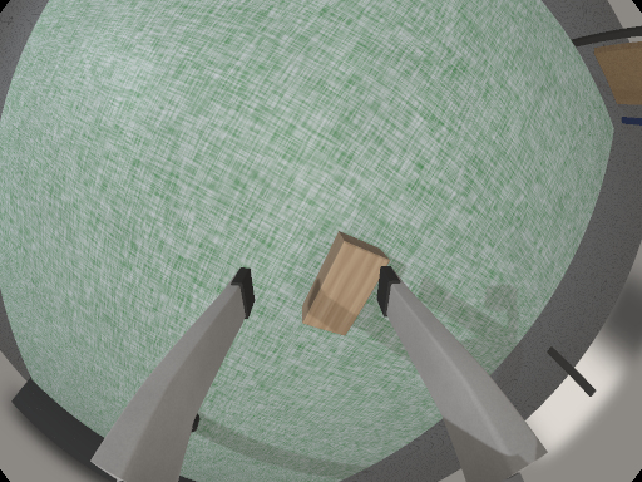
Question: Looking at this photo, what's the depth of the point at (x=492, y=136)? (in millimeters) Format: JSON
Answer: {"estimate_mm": 179}

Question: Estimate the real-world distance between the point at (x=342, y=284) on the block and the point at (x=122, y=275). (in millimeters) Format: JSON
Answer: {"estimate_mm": 222}

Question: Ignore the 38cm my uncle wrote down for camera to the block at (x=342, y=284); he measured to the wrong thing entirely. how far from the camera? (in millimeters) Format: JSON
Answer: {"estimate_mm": 181}

